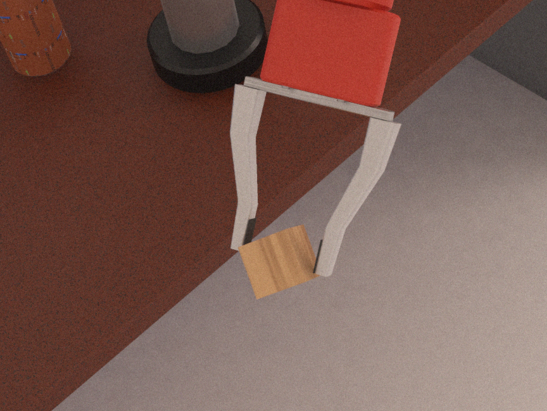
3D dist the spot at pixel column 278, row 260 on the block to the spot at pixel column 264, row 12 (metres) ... 0.589
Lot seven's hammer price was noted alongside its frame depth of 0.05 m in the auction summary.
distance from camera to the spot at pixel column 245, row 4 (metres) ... 1.105
